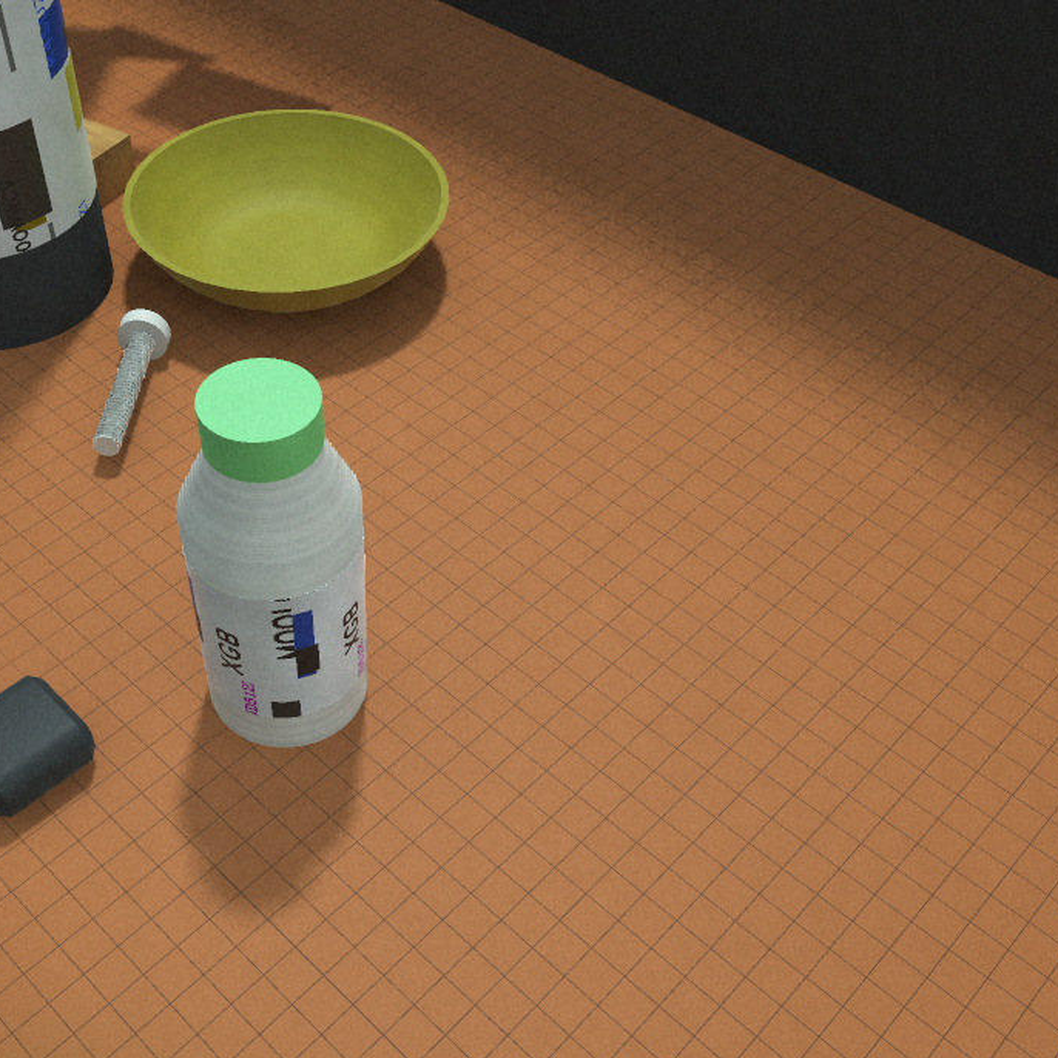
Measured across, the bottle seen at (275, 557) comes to 45 mm.
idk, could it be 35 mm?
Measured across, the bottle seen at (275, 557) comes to 45 mm.
